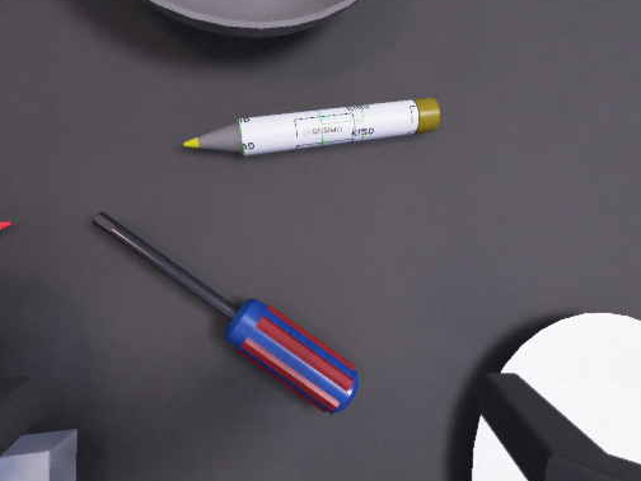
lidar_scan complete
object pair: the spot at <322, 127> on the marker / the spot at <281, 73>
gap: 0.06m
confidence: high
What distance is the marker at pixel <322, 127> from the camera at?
The depth is 0.25m.

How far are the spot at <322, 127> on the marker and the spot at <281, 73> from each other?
I get 0.06m.

